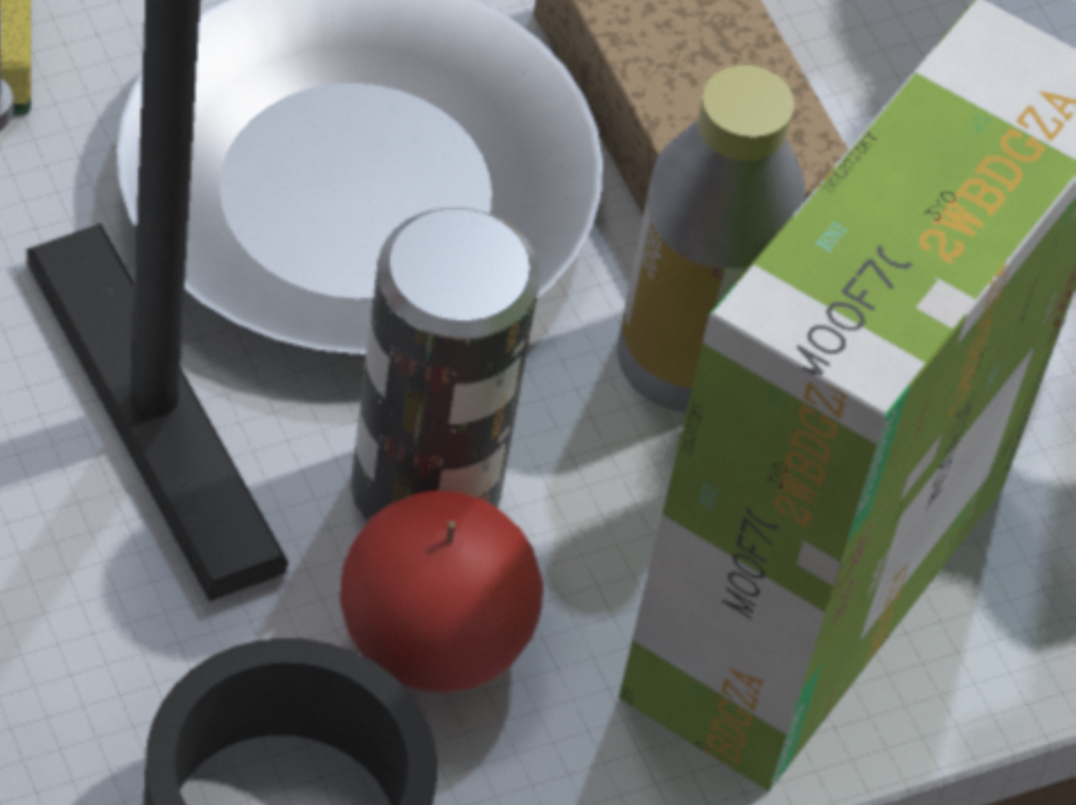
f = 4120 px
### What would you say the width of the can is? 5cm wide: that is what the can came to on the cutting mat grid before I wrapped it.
5cm

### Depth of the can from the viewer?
131cm

